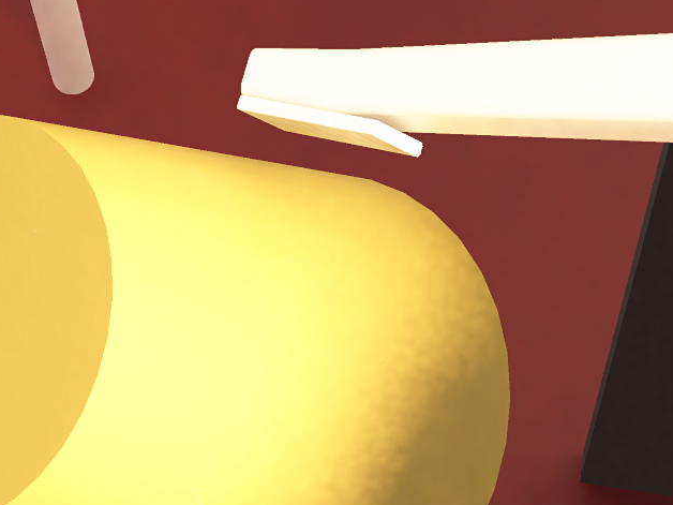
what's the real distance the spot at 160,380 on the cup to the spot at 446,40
They're about 46.7 inches apart.
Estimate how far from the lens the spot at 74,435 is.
9.9 inches from the camera.
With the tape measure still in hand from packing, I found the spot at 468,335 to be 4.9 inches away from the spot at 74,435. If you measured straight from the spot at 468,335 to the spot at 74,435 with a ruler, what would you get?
4.9 inches, as you mentioned.
